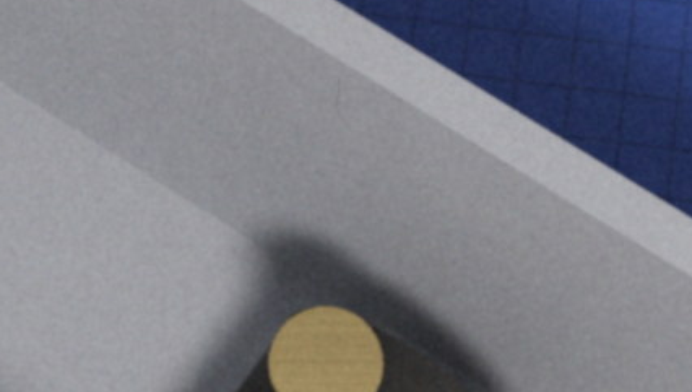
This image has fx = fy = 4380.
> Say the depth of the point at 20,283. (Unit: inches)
38
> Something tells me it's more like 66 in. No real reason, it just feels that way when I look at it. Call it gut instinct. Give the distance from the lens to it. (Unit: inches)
38
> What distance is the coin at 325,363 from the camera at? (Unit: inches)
34
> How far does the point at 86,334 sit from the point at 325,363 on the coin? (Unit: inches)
4
